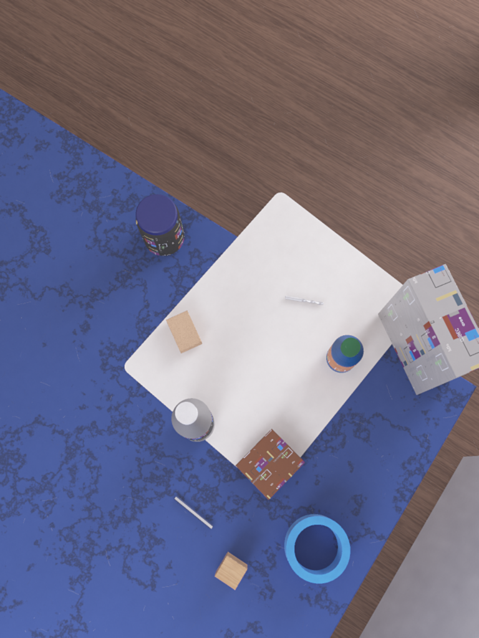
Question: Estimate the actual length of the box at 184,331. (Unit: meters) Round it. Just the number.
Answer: 0.07

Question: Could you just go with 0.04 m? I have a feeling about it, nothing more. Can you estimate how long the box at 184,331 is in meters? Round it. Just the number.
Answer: 0.07

